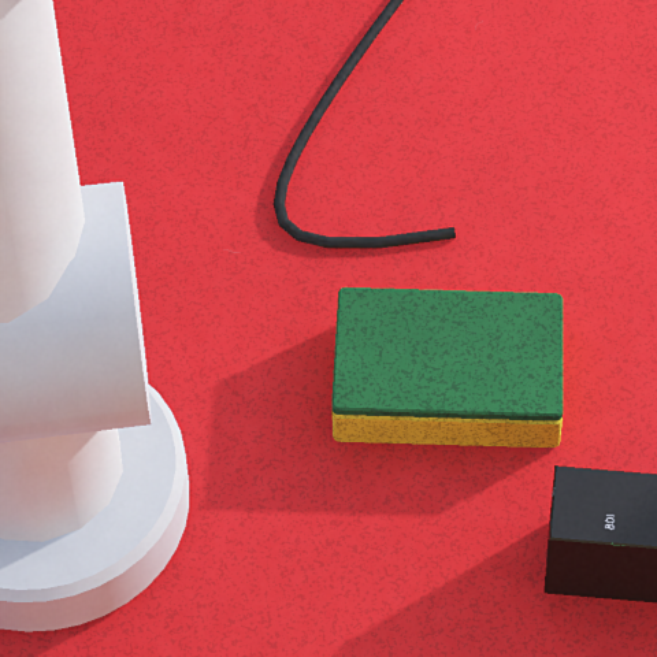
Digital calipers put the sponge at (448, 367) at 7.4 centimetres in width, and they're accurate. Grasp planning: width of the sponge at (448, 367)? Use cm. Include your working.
Real size ≈ 7.4 cm (given)
There's nothing to calculate: the width is 7.4 cm.
